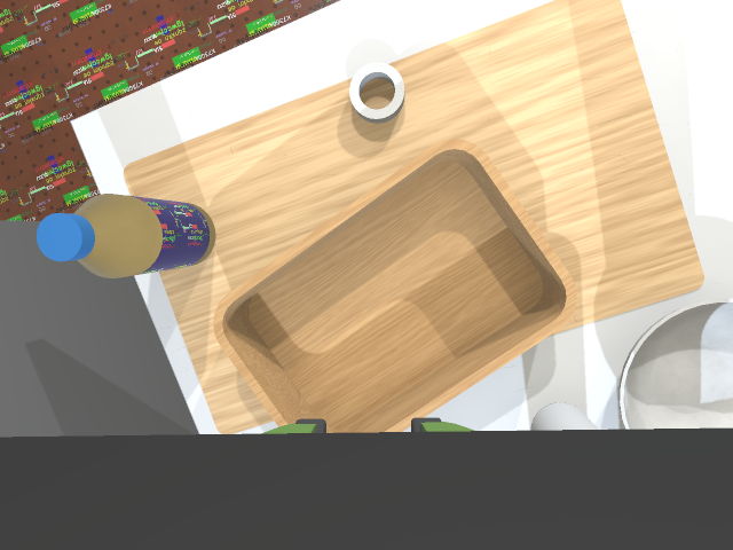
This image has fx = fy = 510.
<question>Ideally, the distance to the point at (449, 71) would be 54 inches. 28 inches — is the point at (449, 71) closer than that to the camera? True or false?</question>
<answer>true</answer>
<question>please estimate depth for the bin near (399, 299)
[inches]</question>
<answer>~19 inches</answer>
